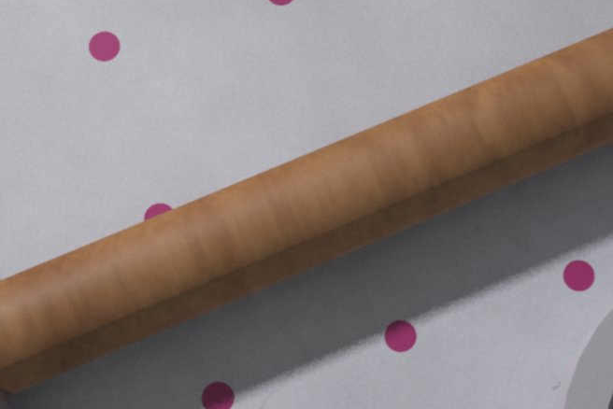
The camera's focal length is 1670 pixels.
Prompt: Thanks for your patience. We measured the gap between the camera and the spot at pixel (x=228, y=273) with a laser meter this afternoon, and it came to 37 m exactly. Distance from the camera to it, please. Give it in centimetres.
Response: 37 m can't be right. It looks like about 36.9 cm.

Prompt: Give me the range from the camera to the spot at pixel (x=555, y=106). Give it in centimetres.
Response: Approximately 37.2 cm.

